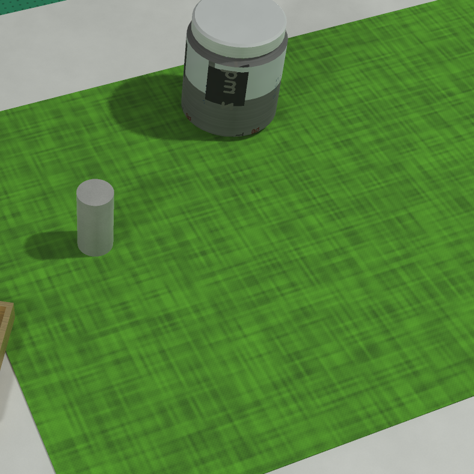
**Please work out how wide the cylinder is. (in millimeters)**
28mm

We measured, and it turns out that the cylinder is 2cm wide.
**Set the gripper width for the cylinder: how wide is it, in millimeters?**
20mm

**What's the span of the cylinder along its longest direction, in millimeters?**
46mm

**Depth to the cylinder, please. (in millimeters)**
576mm

